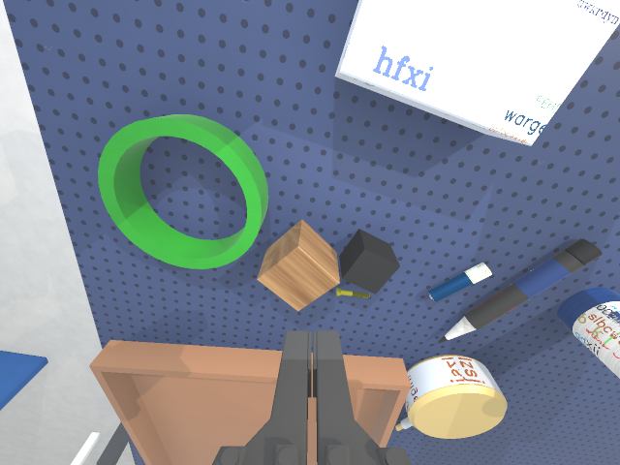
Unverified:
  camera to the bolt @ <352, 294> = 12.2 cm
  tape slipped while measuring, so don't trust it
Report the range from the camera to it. 20.4 cm, roughly.
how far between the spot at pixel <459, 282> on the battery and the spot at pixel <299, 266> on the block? They're about 12.3 cm apart.
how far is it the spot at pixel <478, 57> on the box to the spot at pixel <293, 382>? ~14 cm
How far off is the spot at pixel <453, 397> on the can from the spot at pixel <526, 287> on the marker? I'd say 10.9 cm.
